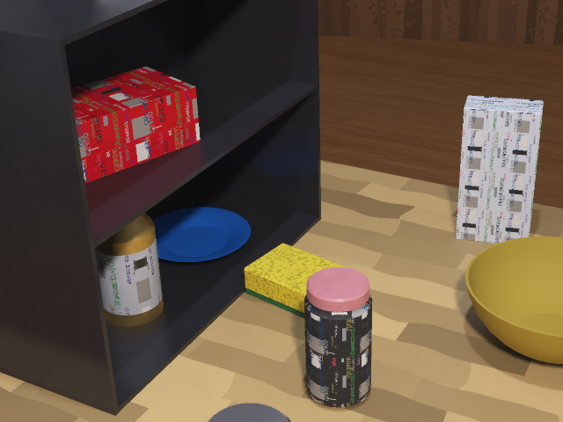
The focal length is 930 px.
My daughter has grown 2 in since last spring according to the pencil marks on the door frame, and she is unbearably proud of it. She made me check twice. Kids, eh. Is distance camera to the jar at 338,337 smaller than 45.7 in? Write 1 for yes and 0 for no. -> 1
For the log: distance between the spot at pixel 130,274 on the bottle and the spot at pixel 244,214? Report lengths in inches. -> The distance is about 11.1 in.
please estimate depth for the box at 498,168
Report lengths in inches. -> Maybe 44.3 in.
